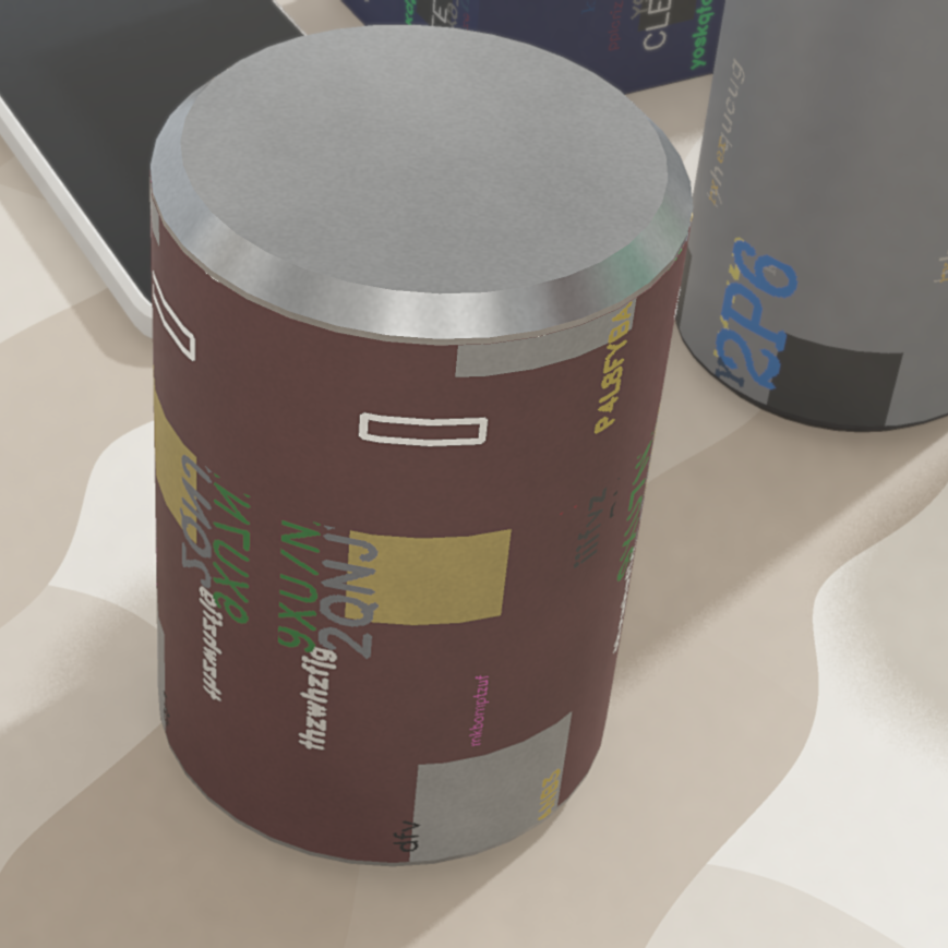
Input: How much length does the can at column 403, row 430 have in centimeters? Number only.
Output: 12.6
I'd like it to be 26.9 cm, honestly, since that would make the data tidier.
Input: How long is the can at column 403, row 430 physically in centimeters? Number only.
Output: 12.6
